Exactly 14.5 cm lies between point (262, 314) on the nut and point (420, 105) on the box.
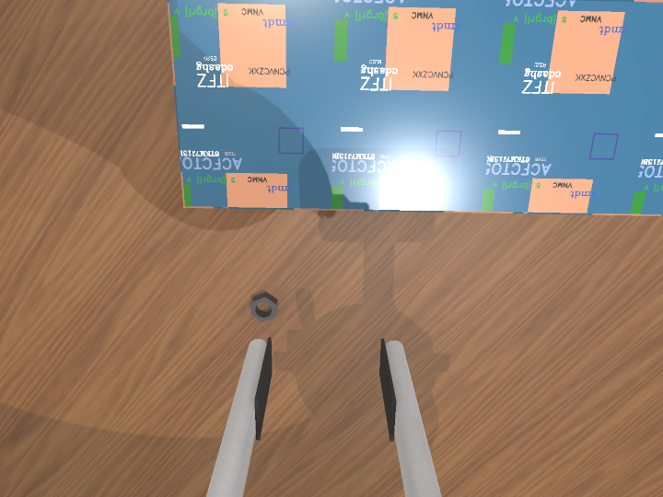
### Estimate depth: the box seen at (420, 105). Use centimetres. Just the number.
17.8

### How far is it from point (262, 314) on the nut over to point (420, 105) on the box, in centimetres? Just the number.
14.5

